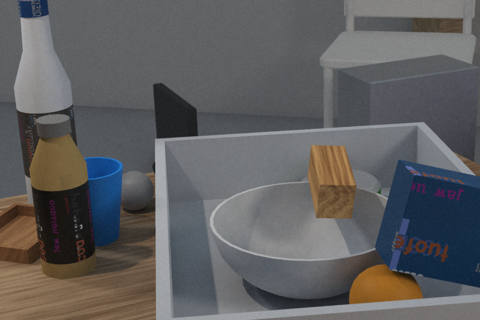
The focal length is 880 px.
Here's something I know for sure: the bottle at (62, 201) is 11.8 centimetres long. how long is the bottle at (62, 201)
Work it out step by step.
Physical size ≈ 11.8 cm, as given
Answer: 11.8 cm
